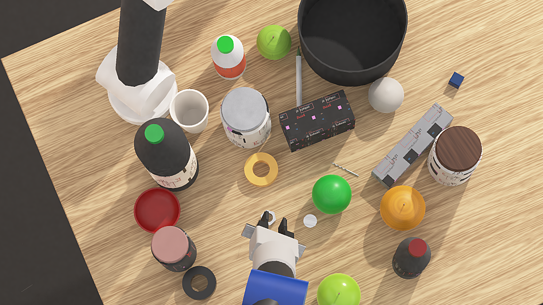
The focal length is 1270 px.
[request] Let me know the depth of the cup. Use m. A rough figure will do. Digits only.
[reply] 2.4
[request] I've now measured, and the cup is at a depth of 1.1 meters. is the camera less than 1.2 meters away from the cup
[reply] Yep.
